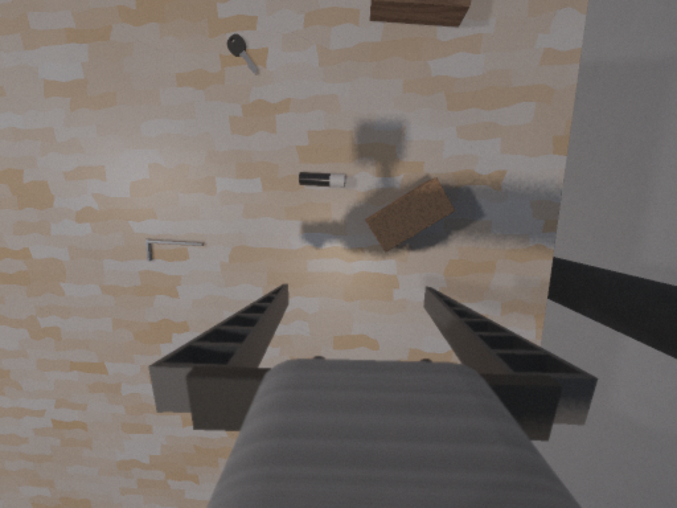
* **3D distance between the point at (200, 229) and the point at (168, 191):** 5.7 centimeters
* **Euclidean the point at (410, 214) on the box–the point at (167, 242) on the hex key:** 28.6 centimeters
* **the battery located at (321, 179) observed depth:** 26.7 centimeters
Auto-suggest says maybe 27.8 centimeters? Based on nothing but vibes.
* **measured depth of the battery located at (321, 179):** 26.7 centimeters
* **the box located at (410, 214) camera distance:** 23.6 centimeters
